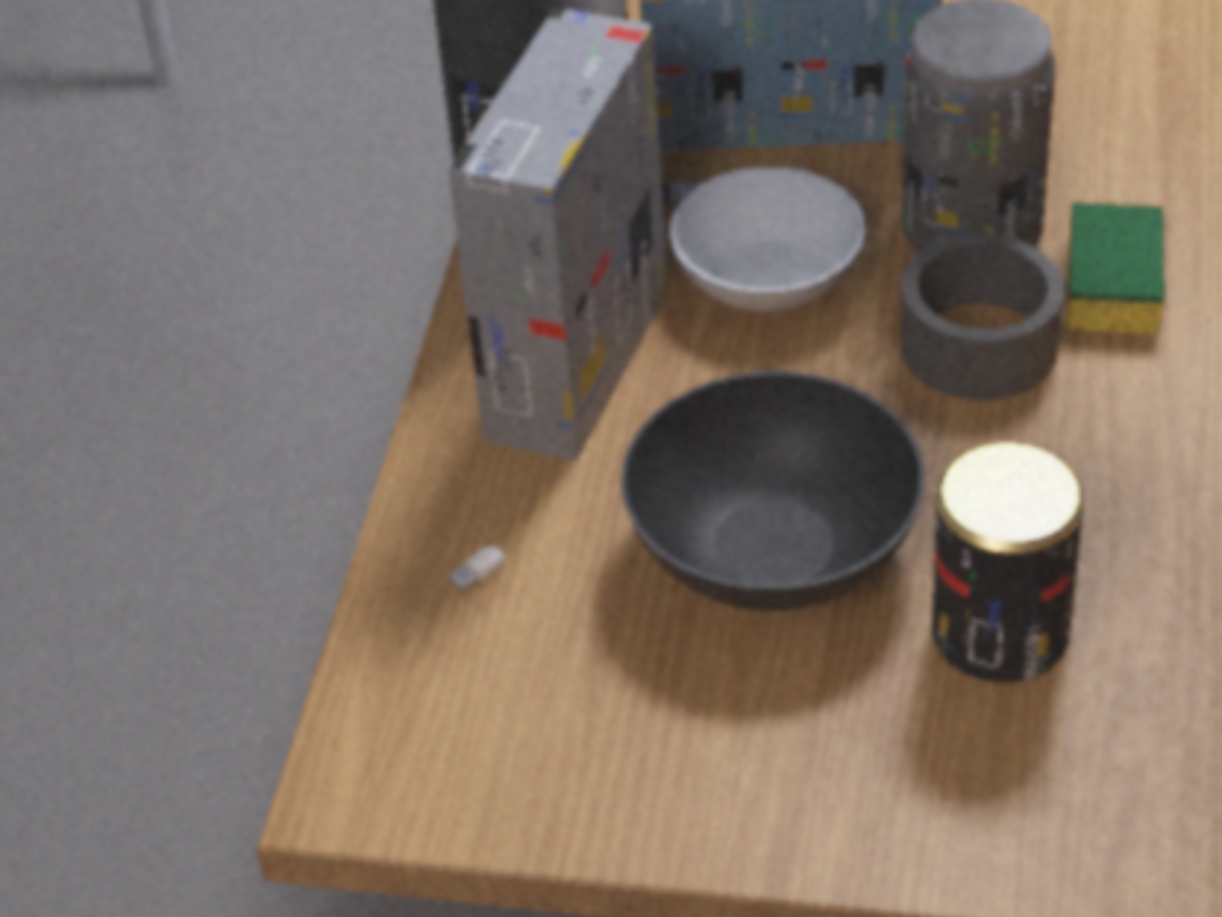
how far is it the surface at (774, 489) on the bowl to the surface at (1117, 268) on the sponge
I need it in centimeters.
26 cm
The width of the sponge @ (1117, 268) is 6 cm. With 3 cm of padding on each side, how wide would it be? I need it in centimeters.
12 cm
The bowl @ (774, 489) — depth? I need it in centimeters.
150 cm
